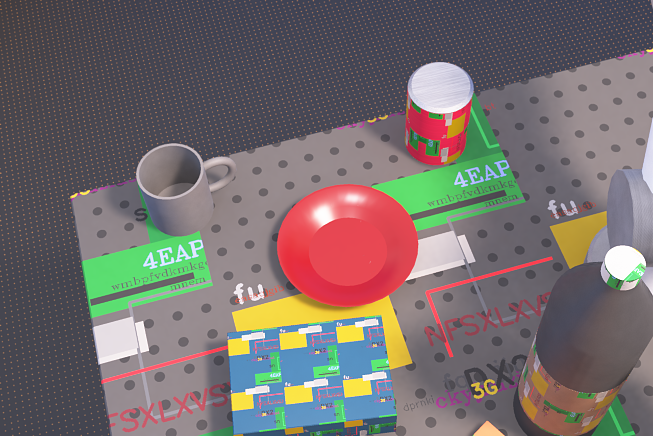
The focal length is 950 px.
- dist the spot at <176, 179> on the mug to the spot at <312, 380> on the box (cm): 32
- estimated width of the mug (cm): 8.9
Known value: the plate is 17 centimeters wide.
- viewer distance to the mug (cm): 121.9
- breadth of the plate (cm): 17
